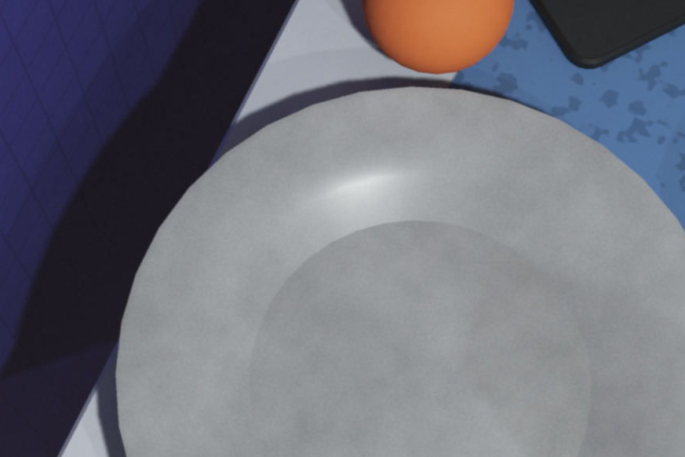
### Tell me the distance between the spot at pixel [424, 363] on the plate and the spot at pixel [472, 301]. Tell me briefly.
About 3.2 cm, straight-line.

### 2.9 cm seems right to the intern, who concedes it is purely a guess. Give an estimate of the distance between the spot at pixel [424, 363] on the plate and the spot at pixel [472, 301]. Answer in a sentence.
I'd say 3.2 cm.

